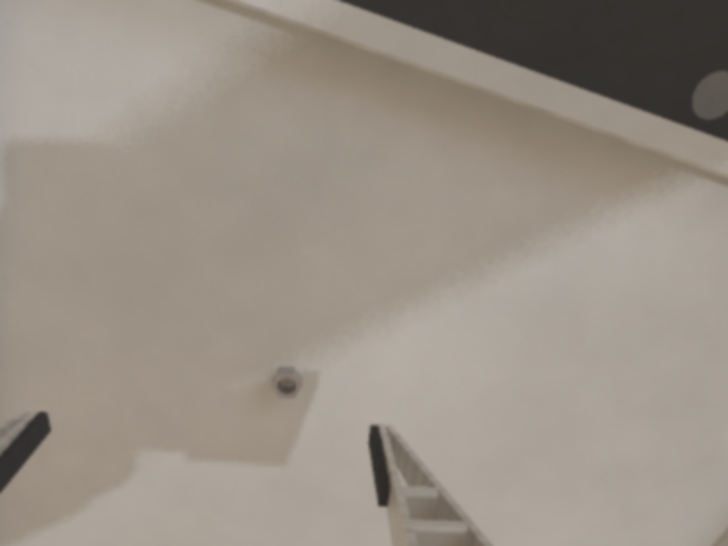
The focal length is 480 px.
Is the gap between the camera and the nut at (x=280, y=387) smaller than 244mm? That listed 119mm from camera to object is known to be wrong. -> Yes.
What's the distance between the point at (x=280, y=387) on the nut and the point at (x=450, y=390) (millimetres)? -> 61mm.
